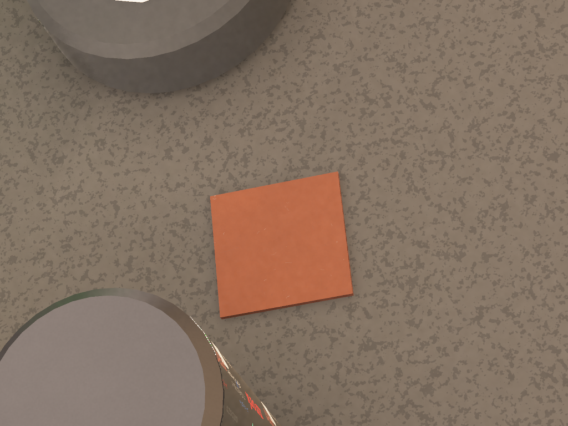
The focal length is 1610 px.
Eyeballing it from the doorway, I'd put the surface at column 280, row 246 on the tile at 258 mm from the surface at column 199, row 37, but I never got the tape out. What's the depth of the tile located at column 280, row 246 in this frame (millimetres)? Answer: Somewhere near 581 mm.
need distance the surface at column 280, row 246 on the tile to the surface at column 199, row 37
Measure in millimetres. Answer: approx 82 mm
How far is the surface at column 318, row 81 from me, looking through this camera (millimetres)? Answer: About 608 mm from the camera.
